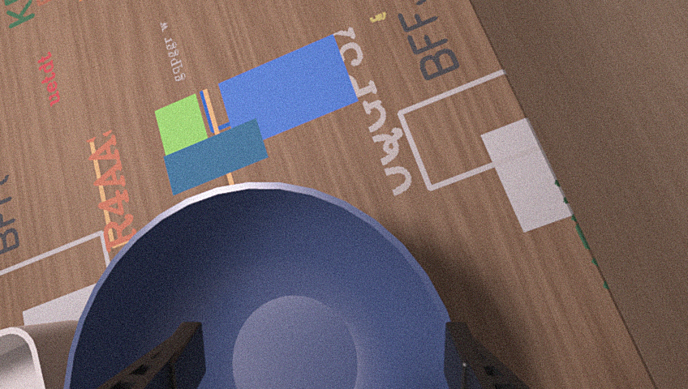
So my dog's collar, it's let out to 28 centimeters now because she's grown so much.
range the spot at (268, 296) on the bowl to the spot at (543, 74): 102 centimeters.
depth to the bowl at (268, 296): 26 centimeters.
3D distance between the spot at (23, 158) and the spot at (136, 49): 12 centimeters.
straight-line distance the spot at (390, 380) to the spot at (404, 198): 10 centimeters.
